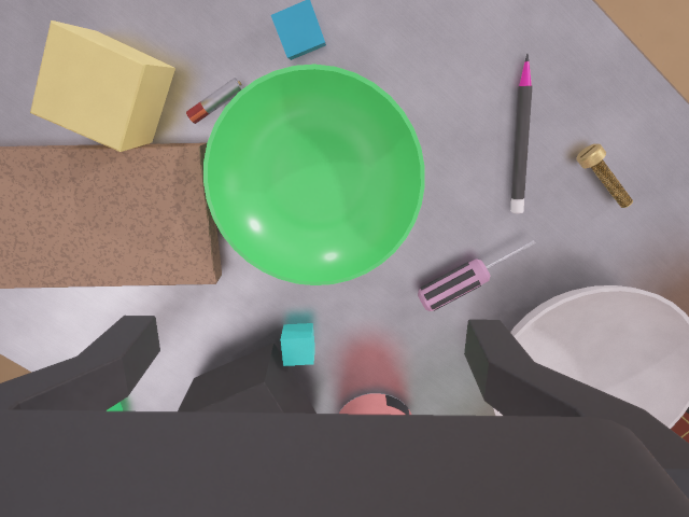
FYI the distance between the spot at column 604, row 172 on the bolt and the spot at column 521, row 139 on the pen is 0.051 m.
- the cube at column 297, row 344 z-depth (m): 0.287
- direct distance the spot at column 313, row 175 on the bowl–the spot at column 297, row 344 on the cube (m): 0.102
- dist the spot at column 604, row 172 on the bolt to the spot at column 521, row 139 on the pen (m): 0.051
